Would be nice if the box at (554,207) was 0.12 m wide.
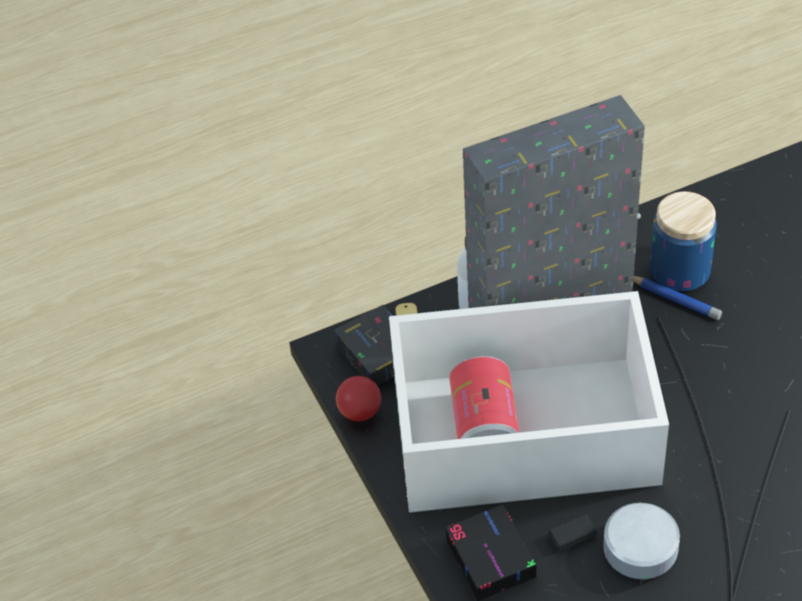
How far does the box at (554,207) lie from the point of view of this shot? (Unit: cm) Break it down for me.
Actual size ≈ 21.5 cm
Edges: (465, 204), (639, 198)
Apparent size = √((639 - 465)² + (204 - 198)²) = 174 px
Focal length ≈ 1690 px
Distance = focal length · actual size / apparent size = 1690 · 21.5 / 174 = 208.8 cm
